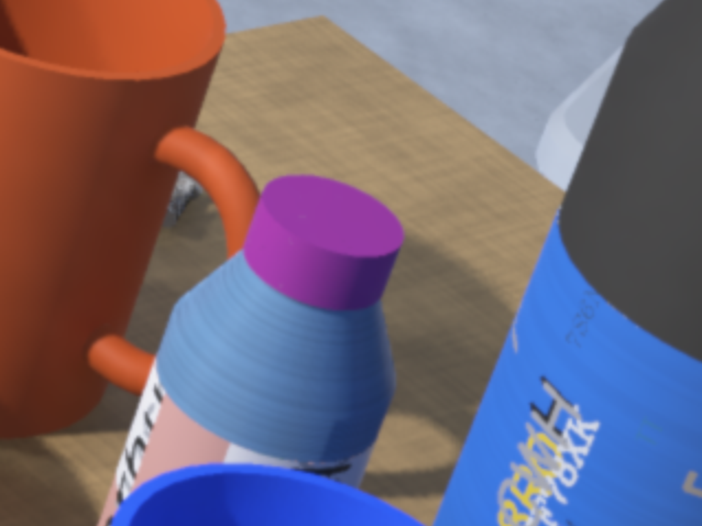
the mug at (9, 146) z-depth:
81 centimeters
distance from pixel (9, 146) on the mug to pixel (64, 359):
6 centimeters
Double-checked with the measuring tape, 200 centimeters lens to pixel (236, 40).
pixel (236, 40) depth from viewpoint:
200 centimeters
